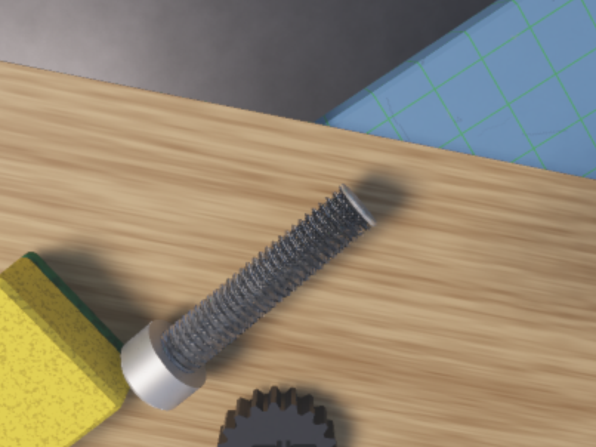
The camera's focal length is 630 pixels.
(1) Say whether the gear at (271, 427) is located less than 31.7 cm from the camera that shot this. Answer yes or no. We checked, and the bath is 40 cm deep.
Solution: yes
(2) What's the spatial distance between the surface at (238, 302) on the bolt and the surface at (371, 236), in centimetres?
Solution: 5.8
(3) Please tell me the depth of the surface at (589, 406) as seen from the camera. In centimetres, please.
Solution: 26.6
